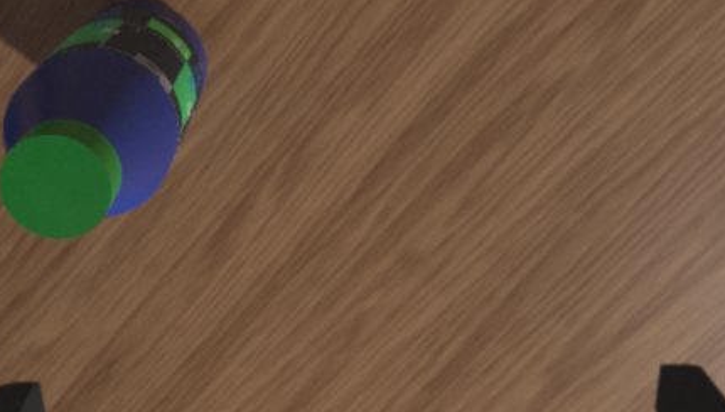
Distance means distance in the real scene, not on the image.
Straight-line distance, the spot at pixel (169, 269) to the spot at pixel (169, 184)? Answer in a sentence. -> The direct distance between the spot at pixel (169, 269) and the spot at pixel (169, 184) works out to 37 mm.
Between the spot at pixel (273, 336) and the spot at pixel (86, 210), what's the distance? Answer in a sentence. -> The distance from the spot at pixel (273, 336) to the spot at pixel (86, 210) is 170 mm.
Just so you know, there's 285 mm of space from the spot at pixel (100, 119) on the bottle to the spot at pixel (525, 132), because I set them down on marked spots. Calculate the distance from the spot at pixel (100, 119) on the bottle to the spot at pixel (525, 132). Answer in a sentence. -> The Euclidean distance from the spot at pixel (100, 119) on the bottle to the spot at pixel (525, 132) measures 285 mm.
